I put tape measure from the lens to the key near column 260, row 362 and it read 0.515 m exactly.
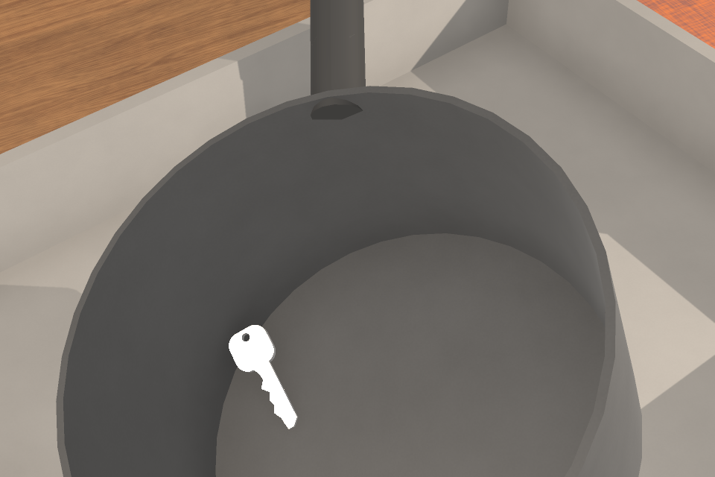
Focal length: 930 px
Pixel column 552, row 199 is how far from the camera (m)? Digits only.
0.401

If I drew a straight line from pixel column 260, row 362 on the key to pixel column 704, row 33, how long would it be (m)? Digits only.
0.526

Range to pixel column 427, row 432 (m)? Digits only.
0.48

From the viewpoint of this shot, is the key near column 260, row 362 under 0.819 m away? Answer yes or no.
yes

